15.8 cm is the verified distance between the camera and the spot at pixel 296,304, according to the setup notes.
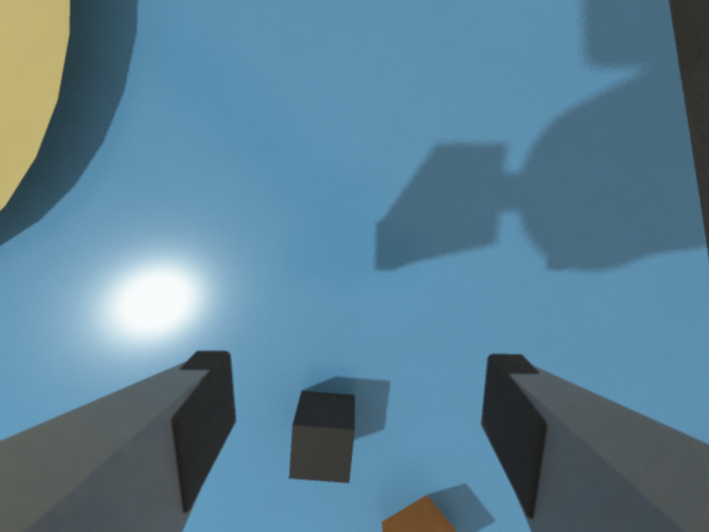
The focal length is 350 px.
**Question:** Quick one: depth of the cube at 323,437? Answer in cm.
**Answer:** 14.3

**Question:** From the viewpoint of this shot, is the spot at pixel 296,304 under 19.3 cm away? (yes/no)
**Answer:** Yes.

